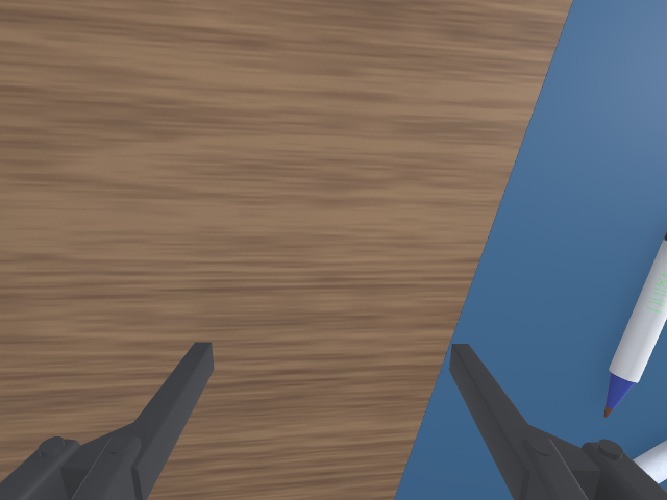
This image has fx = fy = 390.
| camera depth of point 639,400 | 18.8 cm |
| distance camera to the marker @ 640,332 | 16.7 cm |
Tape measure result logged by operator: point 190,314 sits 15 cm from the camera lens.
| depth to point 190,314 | 15 cm |
